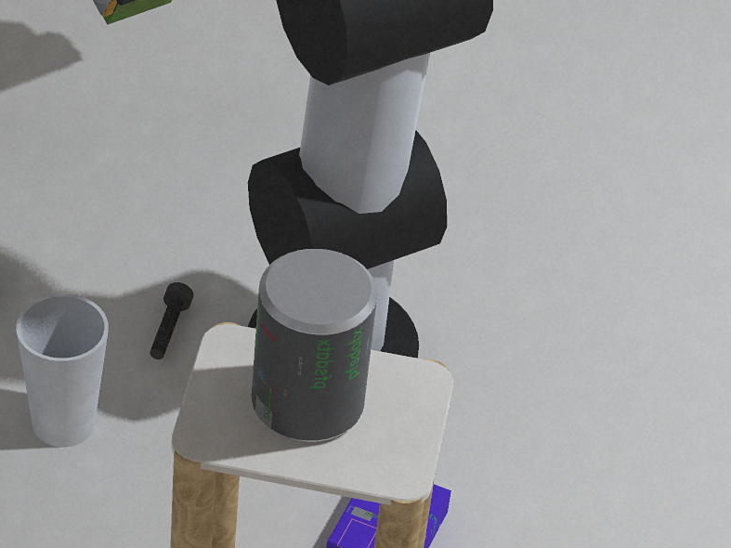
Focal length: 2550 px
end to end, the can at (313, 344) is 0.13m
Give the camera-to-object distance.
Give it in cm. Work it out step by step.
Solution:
Real size = 13.0 cm, as given
Edges: (307, 440), (320, 249)
Size in the image = √((320 - 307)² + (440 - 249)²) = 191 px
Distance = focal length × real size / size in the image = 2550 × 13.0 / 191 = 173.6 cm
